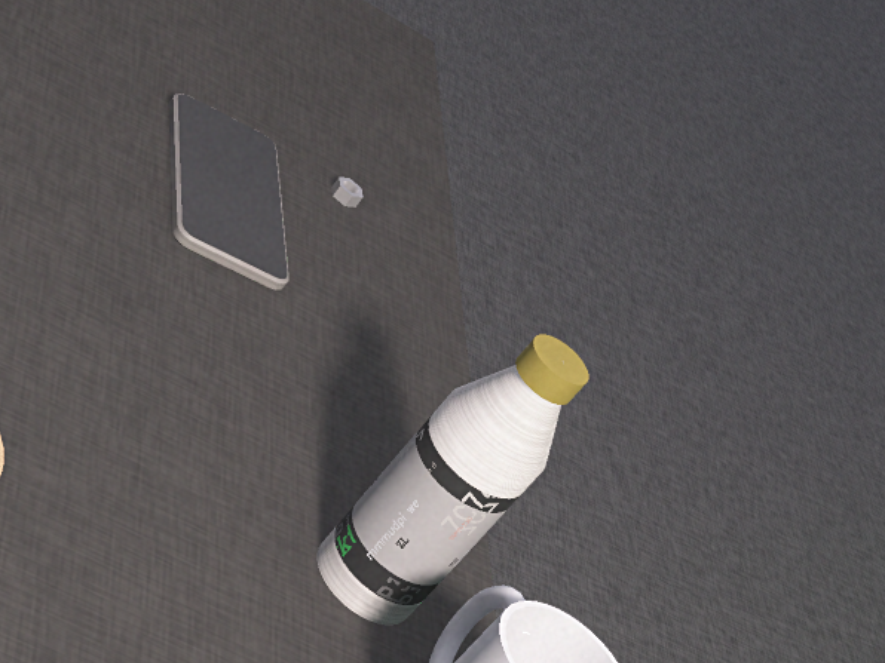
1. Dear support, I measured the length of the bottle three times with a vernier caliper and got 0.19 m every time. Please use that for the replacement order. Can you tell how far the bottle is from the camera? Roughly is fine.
1.15 m.
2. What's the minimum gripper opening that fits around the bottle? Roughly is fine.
0.06 m wide.
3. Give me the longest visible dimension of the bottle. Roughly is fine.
No need to estimate: it's 0.19 m.
